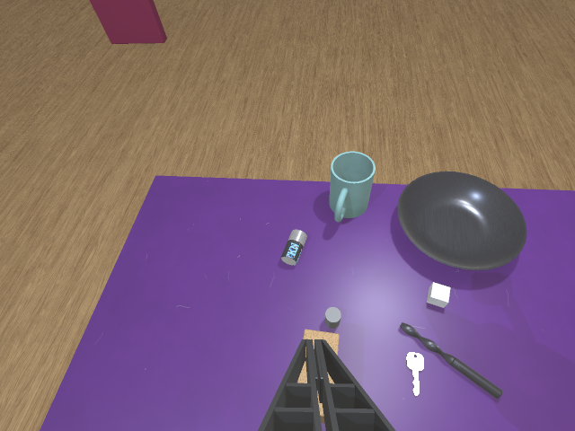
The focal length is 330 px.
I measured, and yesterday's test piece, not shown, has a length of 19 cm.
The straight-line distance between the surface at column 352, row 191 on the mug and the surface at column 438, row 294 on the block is 18.4 cm.
